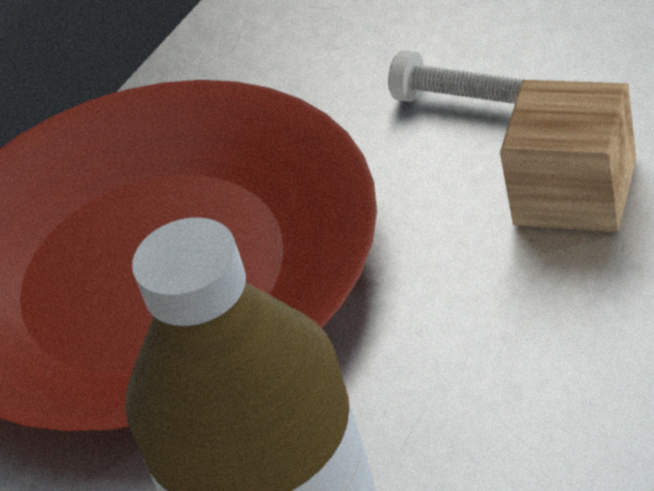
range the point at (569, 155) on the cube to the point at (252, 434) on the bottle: 243 millimetres
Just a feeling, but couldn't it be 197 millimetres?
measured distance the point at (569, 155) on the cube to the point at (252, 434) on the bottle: 243 millimetres
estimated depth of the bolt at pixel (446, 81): 804 millimetres
